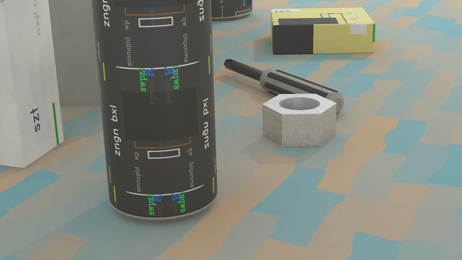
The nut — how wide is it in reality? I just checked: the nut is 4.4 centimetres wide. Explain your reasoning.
Real size ≈ 4.4 cm (given)
No estimate is needed, so the answer is 4.4 cm.
